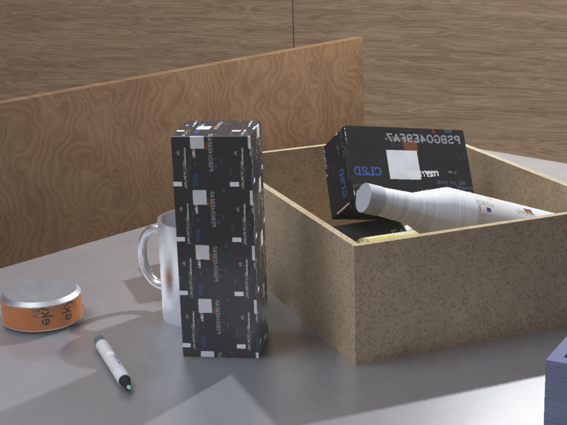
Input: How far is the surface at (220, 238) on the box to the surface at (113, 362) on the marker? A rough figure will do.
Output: 0.16m
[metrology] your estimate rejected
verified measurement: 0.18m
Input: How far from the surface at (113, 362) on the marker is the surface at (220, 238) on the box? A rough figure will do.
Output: 0.18m
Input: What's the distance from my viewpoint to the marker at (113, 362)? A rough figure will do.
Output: 1.29m
